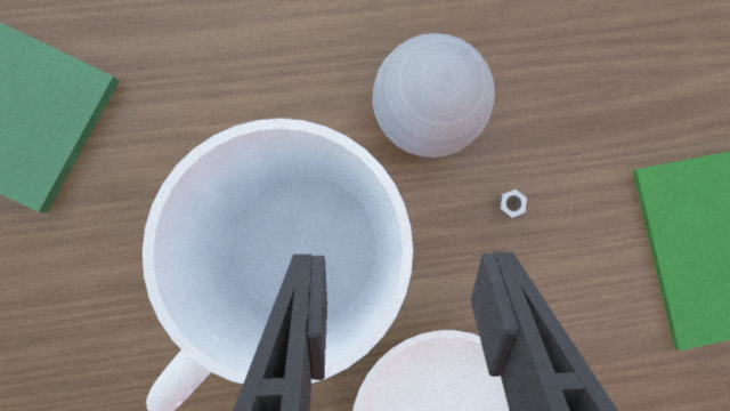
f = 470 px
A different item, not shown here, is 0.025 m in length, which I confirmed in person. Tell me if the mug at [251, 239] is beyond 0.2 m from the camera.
yes
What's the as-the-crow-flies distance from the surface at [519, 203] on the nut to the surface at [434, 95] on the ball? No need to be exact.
0.09 m
